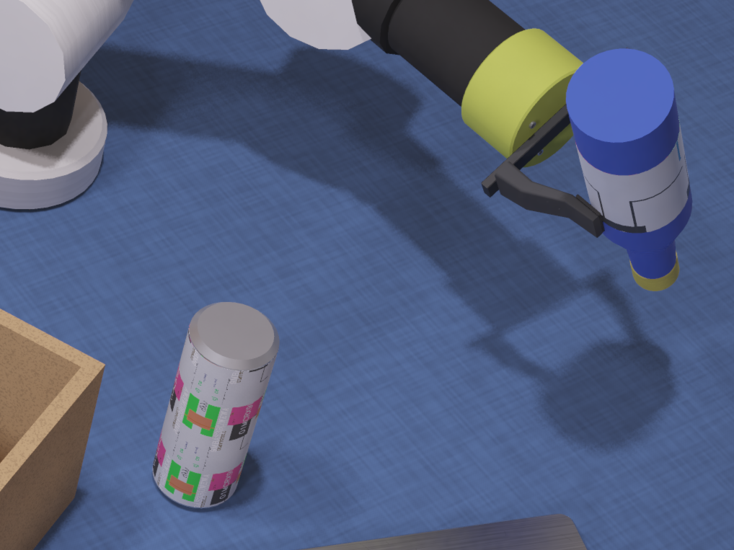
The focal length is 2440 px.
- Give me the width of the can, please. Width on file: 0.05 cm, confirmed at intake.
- Roughly 0.05 metres. The 0.05 cm figure must have the wrong number or unit.
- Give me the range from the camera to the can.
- 1.41 metres, roughly.
